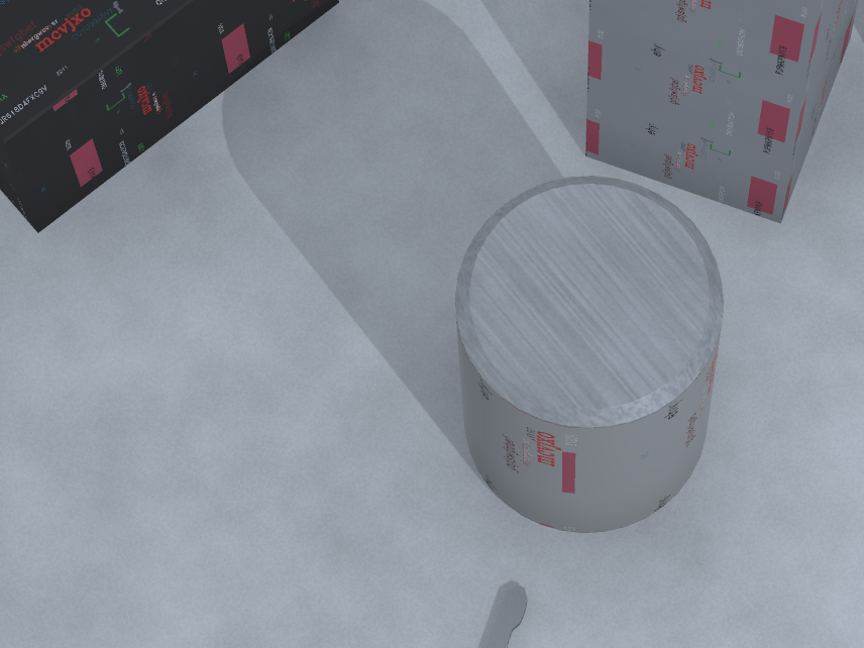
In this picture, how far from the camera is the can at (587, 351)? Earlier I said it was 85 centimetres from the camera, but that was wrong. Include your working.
Real size ≈ 7.1 cm
Opposite edges: (458, 354), (717, 354)
Apparent size = 717 - 458 = 259 px
Focal length ≈ 3350 px
Distance from the camera = focal length * real size / apparent size = 3350 * 7.1 / 259 = 91.8 cm
